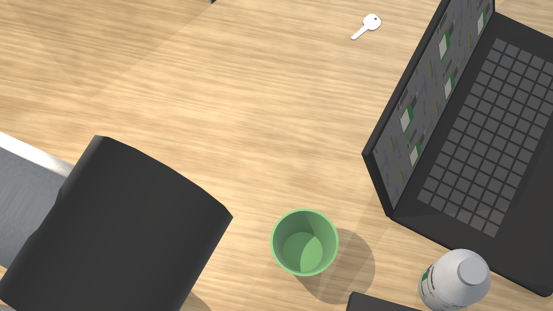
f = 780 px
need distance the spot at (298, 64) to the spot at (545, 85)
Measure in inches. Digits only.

13.5

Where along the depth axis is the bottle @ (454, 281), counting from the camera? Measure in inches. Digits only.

34.5

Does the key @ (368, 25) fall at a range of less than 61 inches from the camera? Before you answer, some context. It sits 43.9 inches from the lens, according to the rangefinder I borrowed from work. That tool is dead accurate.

Yes.

